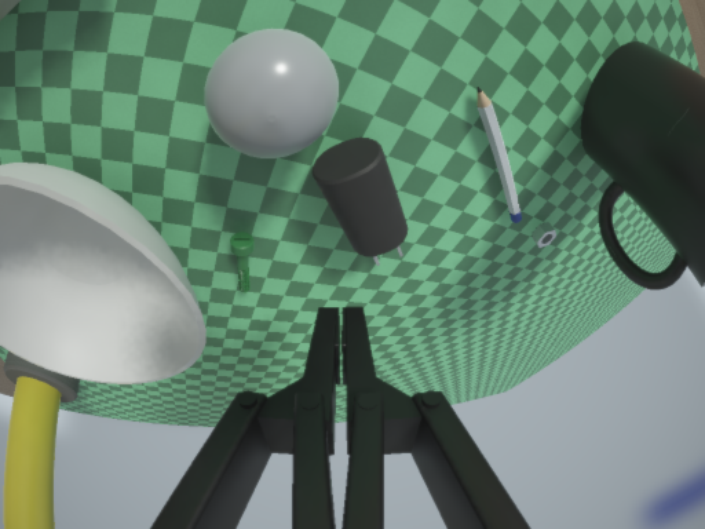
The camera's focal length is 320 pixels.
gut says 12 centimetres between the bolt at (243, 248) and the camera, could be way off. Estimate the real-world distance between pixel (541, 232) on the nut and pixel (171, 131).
22.1 centimetres
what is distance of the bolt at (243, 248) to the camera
13.9 centimetres
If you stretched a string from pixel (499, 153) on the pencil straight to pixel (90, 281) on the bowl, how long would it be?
22.6 centimetres
